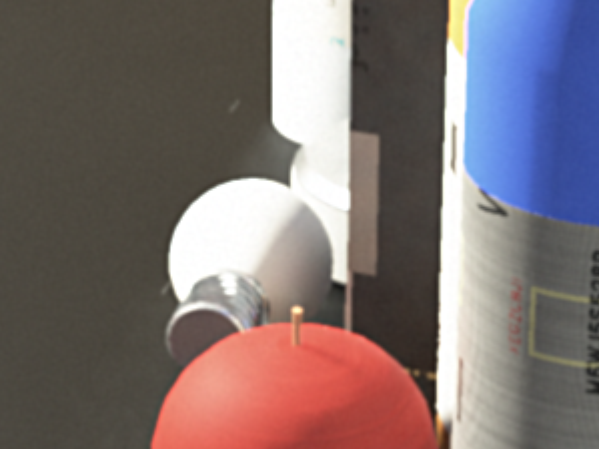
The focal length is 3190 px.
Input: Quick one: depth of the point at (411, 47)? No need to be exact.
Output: roughly 91 cm
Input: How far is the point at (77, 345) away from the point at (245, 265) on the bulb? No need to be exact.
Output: roughly 7 cm
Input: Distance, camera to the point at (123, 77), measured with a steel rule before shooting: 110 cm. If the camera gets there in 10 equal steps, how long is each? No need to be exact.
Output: 11 cm
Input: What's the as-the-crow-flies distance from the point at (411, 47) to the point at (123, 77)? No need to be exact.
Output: roughly 28 cm
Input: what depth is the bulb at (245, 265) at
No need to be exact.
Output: roughly 89 cm
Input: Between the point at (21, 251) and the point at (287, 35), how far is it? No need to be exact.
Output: roughly 13 cm
